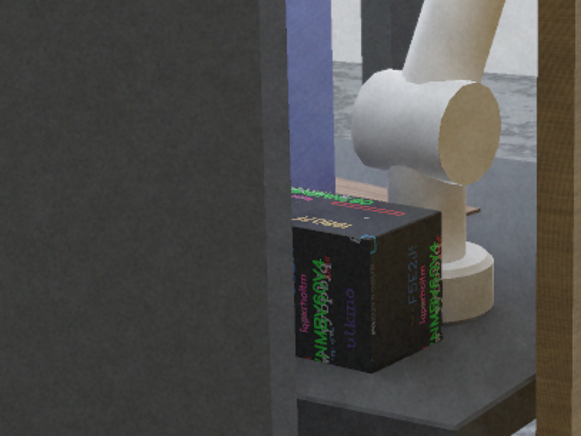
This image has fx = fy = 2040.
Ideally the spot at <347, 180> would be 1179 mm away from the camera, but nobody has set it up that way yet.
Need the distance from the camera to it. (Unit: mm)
Approximately 1558 mm.
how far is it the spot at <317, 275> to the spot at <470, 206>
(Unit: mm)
Around 345 mm, point to point.
